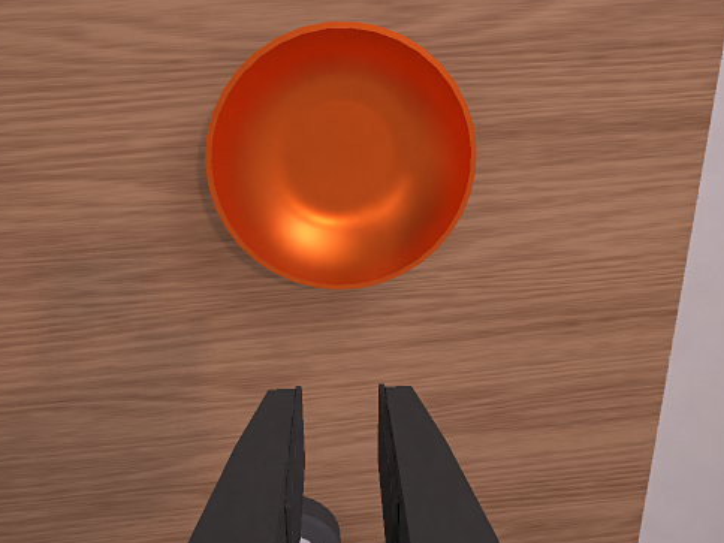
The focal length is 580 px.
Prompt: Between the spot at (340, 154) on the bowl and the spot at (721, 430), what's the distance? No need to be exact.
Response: 140 centimeters.

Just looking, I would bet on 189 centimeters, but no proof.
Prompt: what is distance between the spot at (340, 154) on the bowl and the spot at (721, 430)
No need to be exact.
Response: 140 centimeters.

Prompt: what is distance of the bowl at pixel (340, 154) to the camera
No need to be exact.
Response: 33 centimeters.

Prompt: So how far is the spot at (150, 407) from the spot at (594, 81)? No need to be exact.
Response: 35 centimeters.

